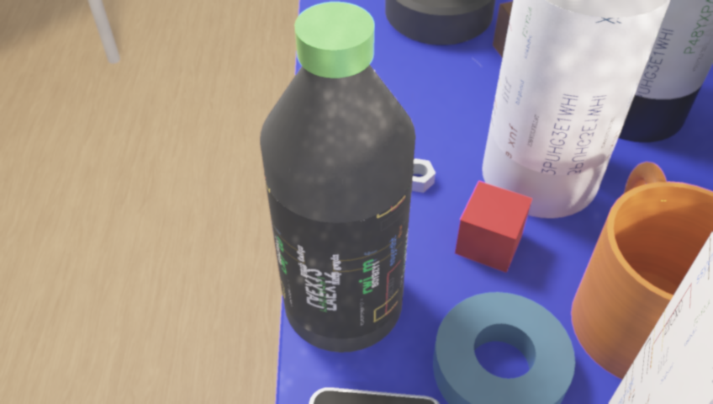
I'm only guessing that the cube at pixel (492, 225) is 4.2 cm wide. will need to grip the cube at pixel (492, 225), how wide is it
3.5 cm.

